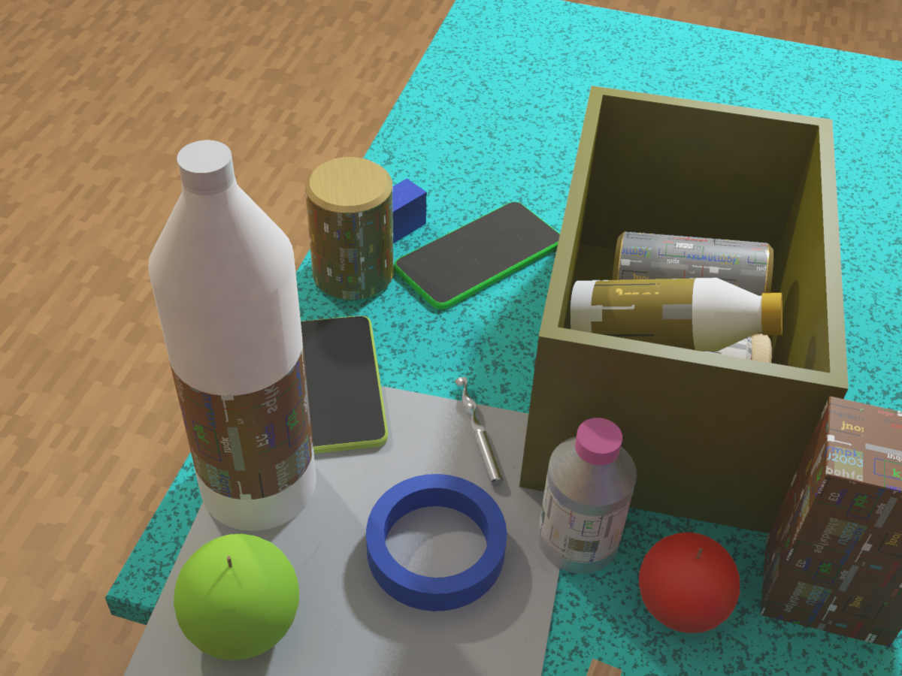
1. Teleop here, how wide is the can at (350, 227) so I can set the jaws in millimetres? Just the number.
71
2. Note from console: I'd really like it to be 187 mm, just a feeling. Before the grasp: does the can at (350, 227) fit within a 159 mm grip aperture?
Yes.
